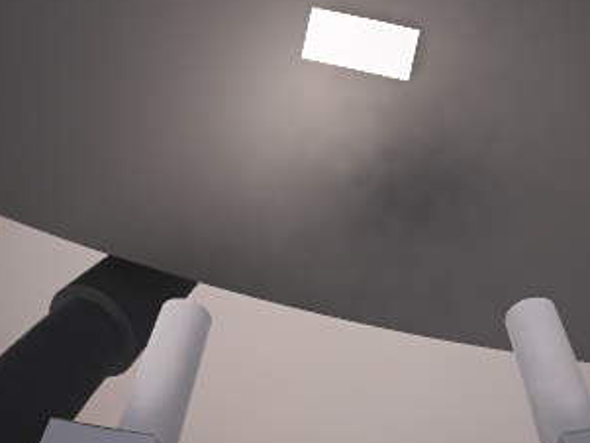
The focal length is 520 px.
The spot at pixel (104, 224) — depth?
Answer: 41.6cm
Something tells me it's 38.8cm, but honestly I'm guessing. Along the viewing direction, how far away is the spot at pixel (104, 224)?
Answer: 41.6cm
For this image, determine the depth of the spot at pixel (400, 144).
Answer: 35.9cm
